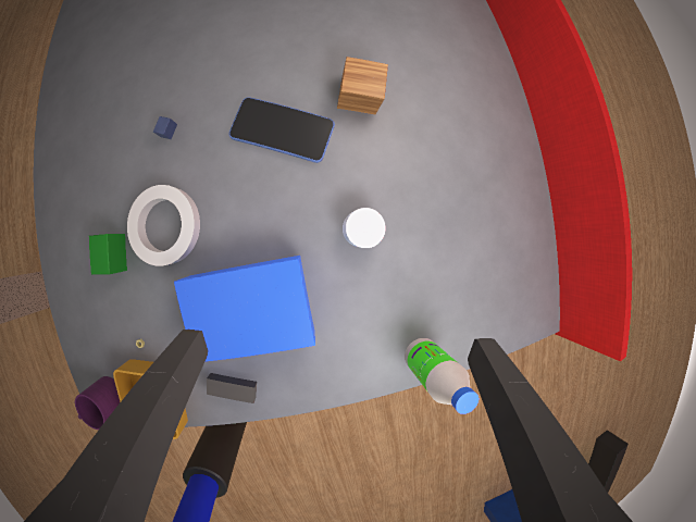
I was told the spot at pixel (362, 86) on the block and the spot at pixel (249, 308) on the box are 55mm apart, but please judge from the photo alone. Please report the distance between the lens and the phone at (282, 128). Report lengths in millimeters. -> About 389mm
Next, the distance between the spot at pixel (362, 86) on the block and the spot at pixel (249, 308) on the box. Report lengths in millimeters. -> About 319mm
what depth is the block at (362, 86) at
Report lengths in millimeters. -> About 349mm
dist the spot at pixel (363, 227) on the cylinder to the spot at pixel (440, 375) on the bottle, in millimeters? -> About 210mm
